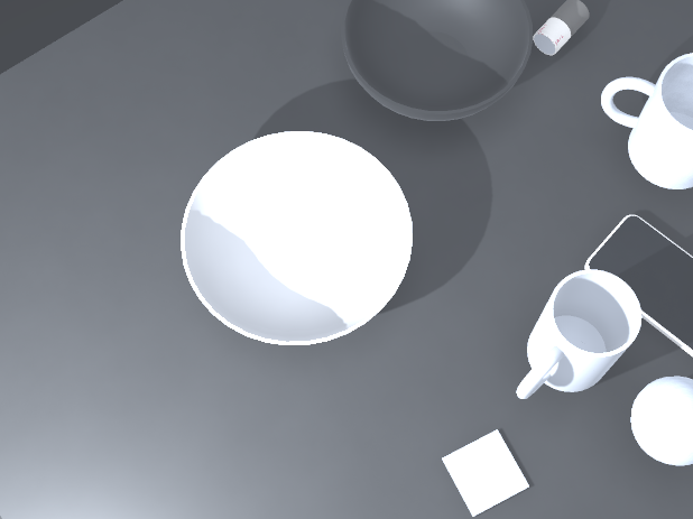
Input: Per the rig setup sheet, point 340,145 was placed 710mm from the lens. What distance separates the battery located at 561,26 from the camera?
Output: That's 771mm.
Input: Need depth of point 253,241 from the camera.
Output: The camera is 730mm from point 253,241.
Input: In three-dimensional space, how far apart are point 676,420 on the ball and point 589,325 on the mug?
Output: Straight line: 101mm.
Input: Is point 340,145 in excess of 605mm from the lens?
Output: Yes.
